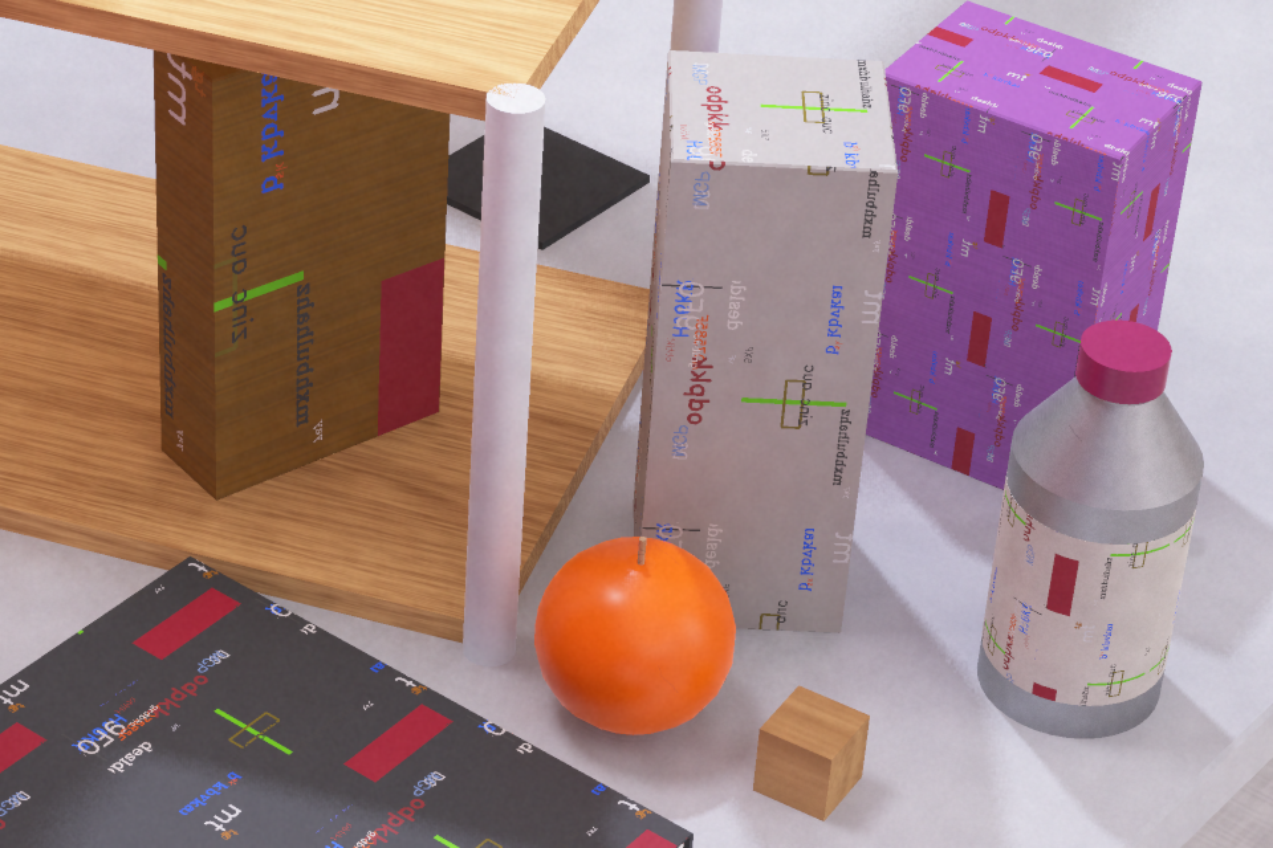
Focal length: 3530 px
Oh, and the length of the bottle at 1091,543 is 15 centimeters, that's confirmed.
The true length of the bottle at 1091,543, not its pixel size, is 15 centimeters.
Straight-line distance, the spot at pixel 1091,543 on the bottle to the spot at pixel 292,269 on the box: 29.6 centimeters.
